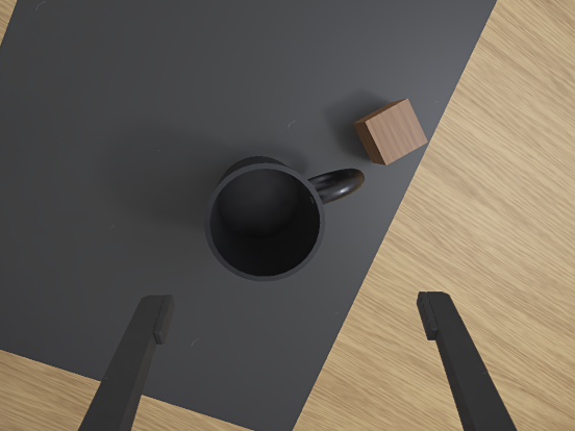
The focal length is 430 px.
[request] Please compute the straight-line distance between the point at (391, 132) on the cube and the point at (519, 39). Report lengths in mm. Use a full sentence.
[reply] Measured point to point, the point at (391, 132) on the cube and the point at (519, 39) are 141 millimeters apart.
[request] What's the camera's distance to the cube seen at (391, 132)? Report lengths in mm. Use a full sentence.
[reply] The distance from the camera to the cube seen at (391, 132) is 299 millimeters.
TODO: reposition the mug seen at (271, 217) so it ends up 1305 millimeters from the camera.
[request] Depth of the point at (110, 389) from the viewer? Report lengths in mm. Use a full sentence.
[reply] The distance between the lens and the point at (110, 389) is 106 millimeters.
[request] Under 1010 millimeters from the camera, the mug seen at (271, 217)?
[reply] yes
